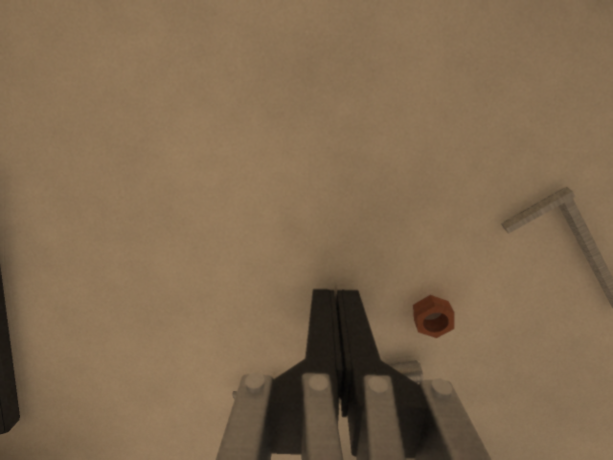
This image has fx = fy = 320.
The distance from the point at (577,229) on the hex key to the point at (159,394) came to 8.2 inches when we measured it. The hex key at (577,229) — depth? 4.6 inches
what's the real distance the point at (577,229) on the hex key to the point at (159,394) 8.2 inches
